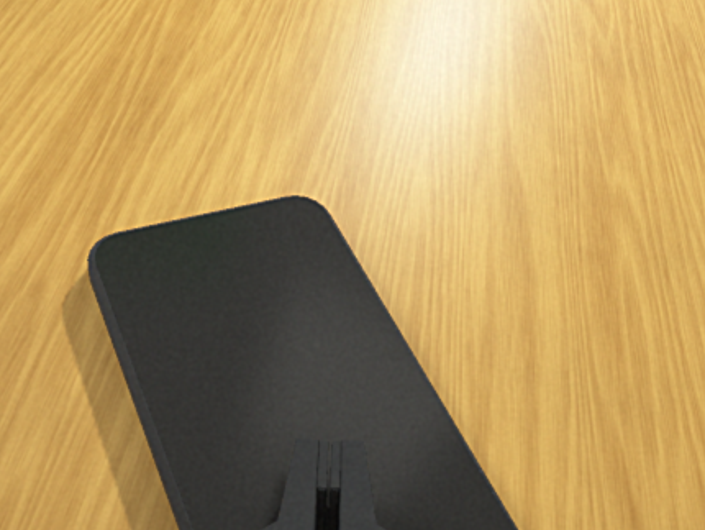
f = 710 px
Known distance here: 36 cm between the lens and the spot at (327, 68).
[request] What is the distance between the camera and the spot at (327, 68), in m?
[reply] 0.36 meters.
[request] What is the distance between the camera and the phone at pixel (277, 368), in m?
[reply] Approximately 0.236 meters.
